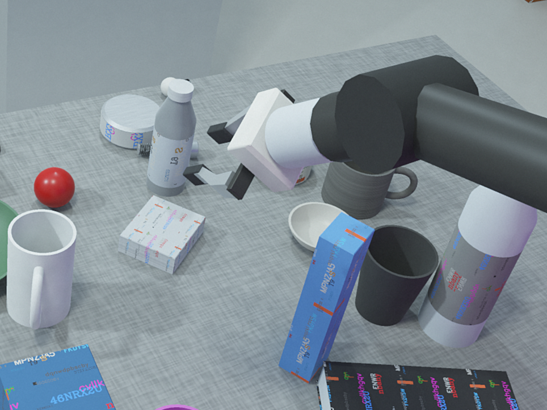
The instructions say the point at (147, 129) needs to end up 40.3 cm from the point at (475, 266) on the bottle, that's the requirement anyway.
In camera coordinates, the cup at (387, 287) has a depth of 103.8 cm.
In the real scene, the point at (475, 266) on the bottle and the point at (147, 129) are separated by 47.7 cm, point to point.
